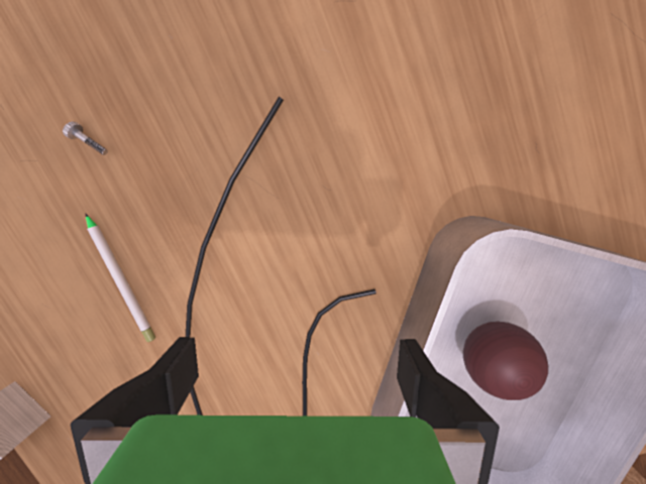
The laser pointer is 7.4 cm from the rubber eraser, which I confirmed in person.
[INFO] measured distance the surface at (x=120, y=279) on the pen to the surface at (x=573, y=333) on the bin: 40.7 cm
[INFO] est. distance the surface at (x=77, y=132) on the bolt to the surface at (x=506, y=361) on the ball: 37.6 cm
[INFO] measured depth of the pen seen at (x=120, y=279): 28.2 cm
